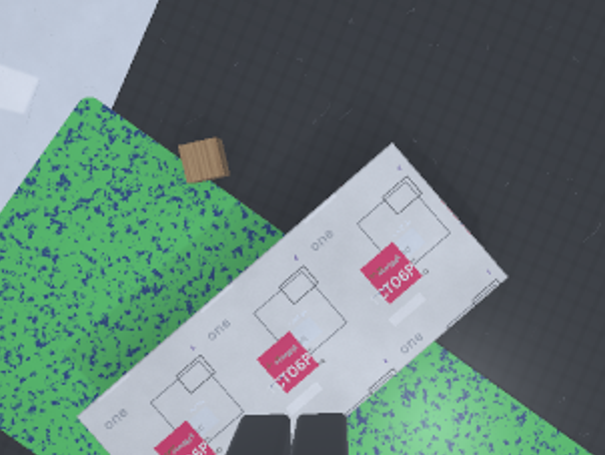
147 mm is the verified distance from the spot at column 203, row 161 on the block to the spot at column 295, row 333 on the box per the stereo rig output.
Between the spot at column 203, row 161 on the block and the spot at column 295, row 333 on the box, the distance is 147 mm.
